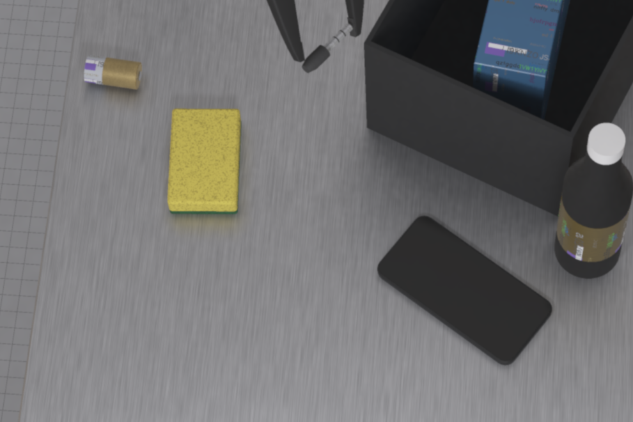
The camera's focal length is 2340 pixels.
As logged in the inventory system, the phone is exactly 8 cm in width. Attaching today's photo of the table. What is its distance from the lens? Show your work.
Real size ~ 8.0 cm (given)
Edges: (441, 321), (487, 258)
Size in the image = sqrt((487 - 441)**2 + (321 - 258)**2) = 78 px
Distance from the camera = focal length * real size / size in the image = 2340 * 8.0 / 78 = 240.0 cm
